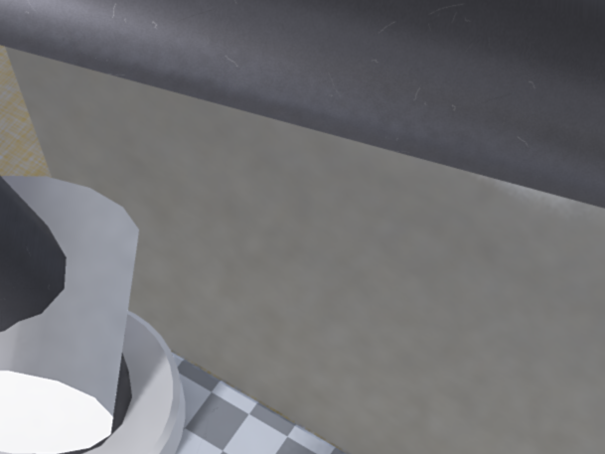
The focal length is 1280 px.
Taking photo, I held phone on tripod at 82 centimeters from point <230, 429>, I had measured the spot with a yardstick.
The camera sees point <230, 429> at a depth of 82 centimeters.
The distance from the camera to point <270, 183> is 132.8 centimeters.
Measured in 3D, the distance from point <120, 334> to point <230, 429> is 15.1 centimeters.
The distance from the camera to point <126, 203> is 158.6 centimeters.
